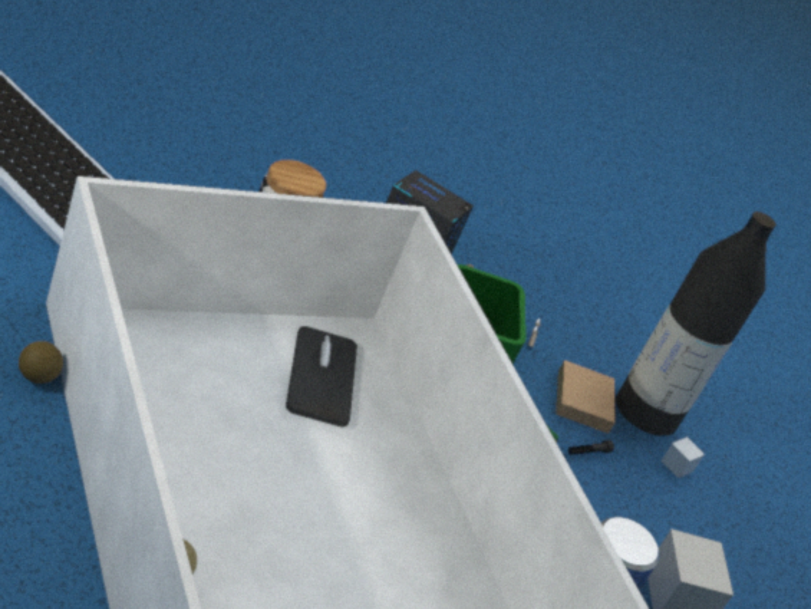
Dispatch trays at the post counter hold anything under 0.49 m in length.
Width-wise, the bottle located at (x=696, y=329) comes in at 0.08 m.
